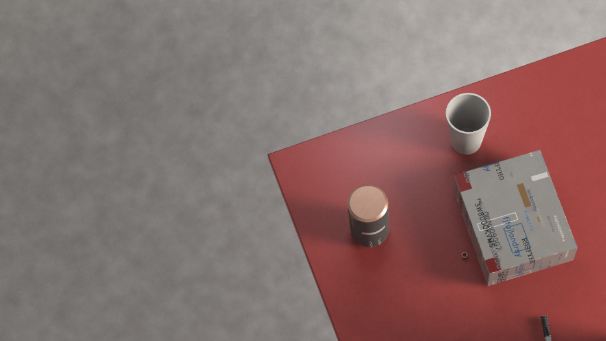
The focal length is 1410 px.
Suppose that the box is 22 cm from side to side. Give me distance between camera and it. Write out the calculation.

True size = 22.0 cm (your figure)
Edge pixels: (469, 233), (559, 201)
Apparent size = √((559 − 469)² + (233 − 201)²) = 96 px
Depth = focal length × true size / apparent size = 1410 × 22.0 / 96 = 323.1 cm
